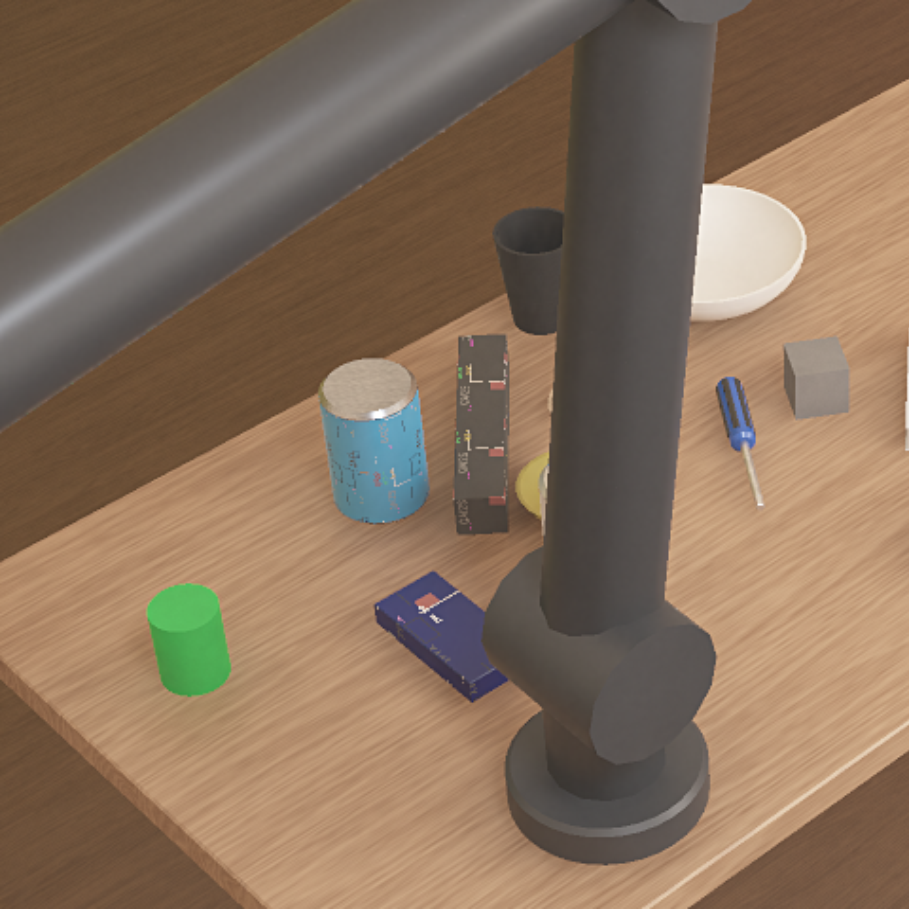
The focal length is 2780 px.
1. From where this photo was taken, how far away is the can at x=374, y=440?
6.8 ft.
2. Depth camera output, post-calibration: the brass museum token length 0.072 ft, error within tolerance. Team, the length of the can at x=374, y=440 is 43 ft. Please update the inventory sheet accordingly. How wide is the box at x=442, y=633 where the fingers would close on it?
0.2 ft.
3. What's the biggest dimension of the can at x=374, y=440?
Roughly 0.4 ft. The 43 ft figure must have the wrong number or unit.
